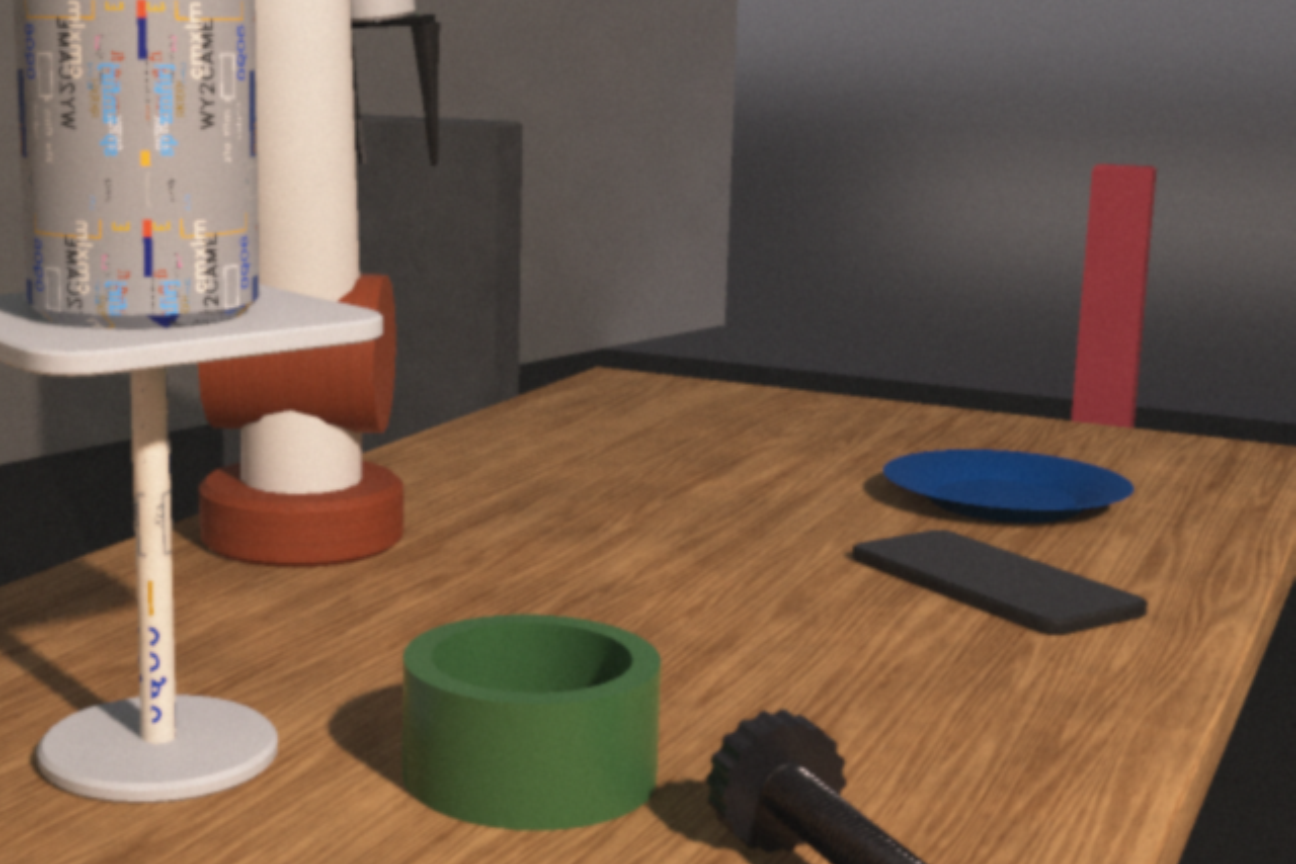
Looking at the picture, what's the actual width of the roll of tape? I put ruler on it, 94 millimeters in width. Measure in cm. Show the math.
Real span ~ 9.4 cm (as stated)
There's nothing to calculate: the width is 9.4 cm.
